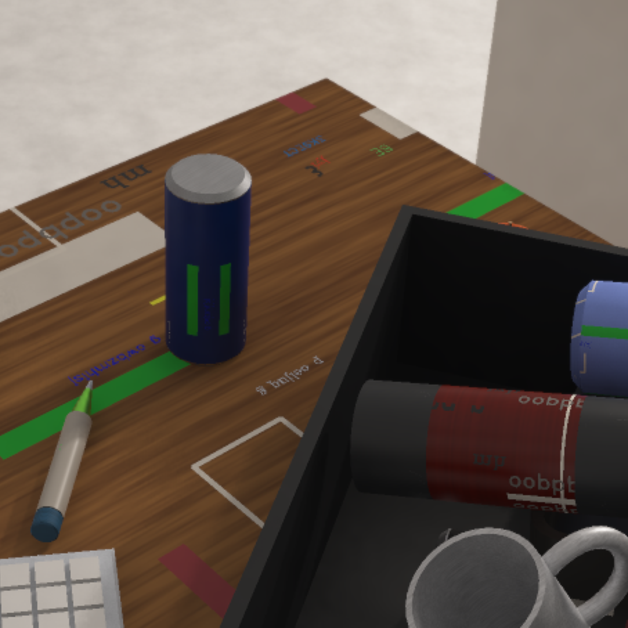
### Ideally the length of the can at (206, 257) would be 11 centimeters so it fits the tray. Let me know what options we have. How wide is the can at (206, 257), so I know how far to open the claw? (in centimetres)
5.2

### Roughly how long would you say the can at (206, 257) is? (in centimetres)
13.9

